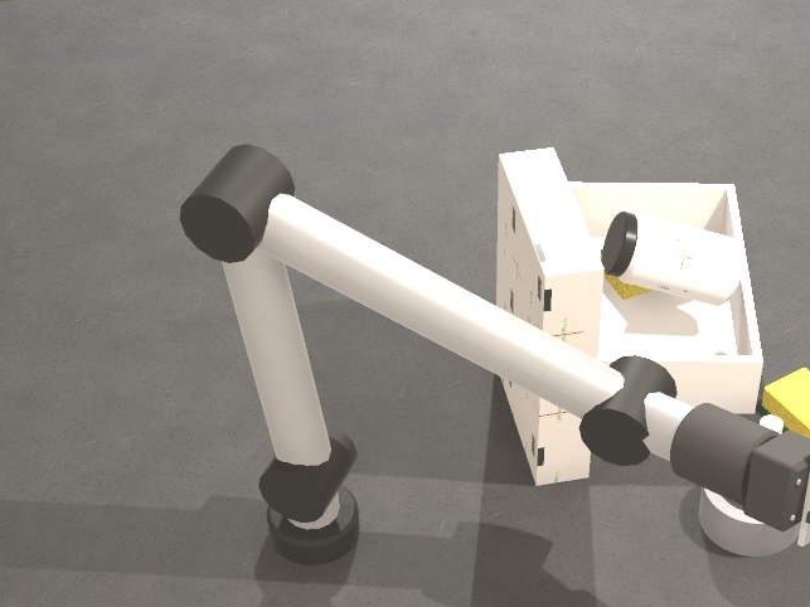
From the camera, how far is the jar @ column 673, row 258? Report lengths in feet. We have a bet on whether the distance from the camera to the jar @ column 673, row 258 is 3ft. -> Somewhere near 5.9ft.
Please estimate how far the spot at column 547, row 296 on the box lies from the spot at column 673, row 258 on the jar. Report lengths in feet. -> About 0.9ft.
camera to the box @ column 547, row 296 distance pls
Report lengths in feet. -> It's roughly 5.1ft from the lens.
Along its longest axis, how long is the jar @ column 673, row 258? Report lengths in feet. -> It's 0.5ft long.
